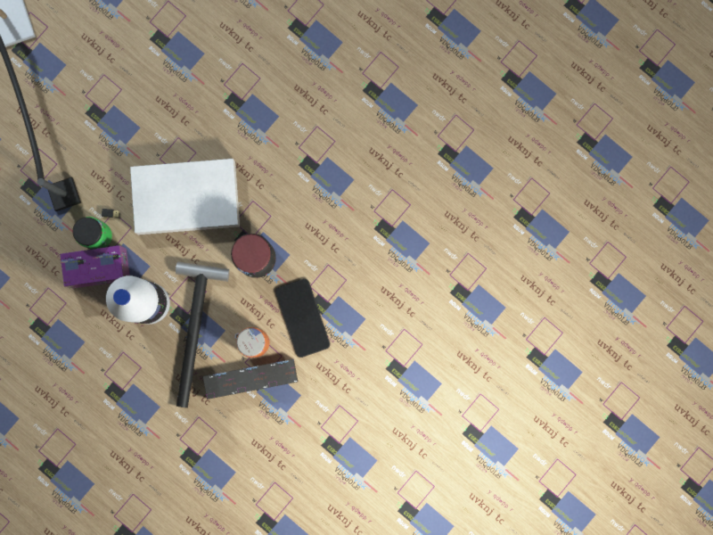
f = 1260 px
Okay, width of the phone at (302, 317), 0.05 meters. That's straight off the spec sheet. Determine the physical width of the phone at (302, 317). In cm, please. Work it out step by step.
Physical span ≈ 5.0 cm (as stated)
Answer: 5.0 cm
